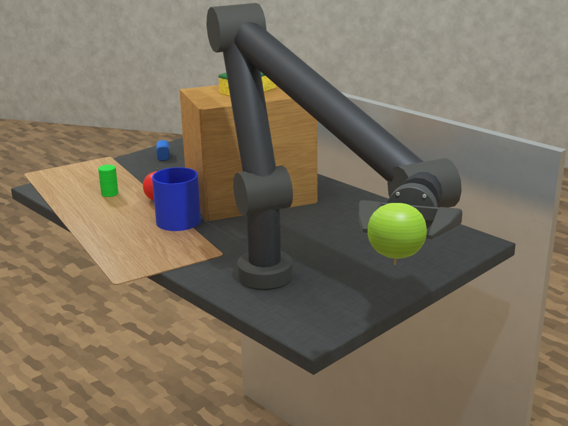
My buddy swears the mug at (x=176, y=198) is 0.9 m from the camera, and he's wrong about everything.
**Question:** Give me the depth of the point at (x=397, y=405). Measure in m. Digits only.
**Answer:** 2.1

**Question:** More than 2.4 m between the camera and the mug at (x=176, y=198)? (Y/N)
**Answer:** N

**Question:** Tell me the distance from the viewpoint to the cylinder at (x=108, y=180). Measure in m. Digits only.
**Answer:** 1.8

